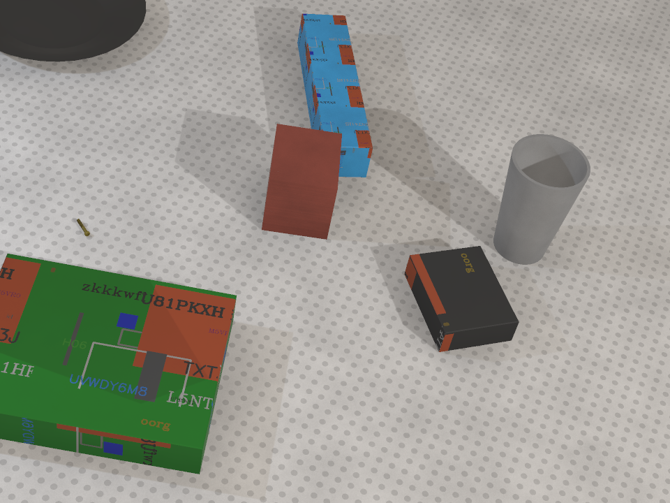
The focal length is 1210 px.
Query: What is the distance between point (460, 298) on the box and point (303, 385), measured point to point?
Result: 16 cm
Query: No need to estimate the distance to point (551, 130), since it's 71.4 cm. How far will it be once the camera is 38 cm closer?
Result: 33.4 cm
